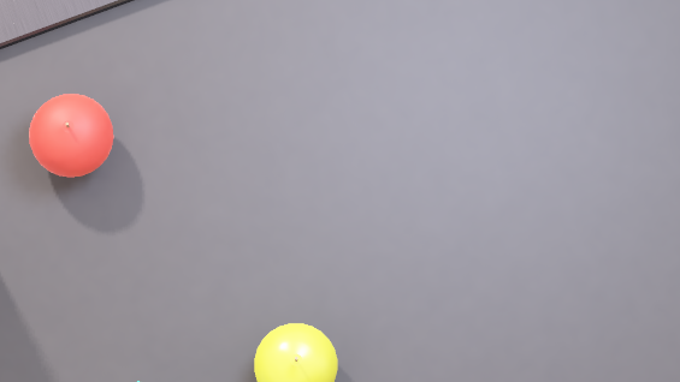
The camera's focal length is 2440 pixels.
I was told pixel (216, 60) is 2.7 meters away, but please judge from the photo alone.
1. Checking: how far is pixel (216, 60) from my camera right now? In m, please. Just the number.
1.99
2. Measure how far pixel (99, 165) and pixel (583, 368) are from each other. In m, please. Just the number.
0.42
